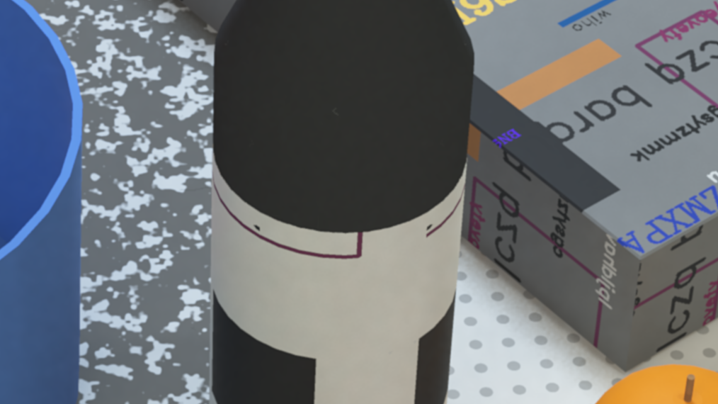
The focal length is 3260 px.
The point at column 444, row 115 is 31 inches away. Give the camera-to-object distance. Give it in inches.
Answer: 31
